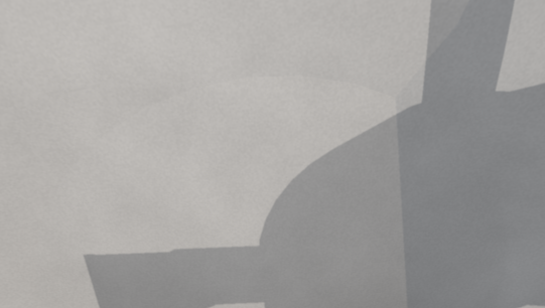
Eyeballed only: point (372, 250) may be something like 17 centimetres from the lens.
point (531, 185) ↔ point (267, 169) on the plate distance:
7 centimetres
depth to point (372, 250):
11.1 centimetres
